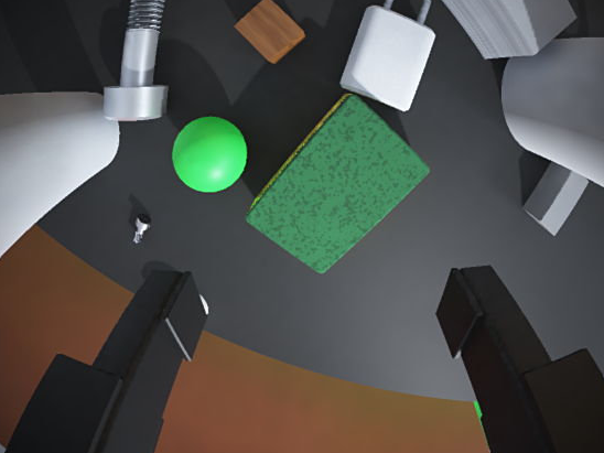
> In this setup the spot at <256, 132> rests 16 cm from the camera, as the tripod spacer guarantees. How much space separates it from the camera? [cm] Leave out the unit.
16
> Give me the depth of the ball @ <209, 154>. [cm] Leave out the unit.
12.7
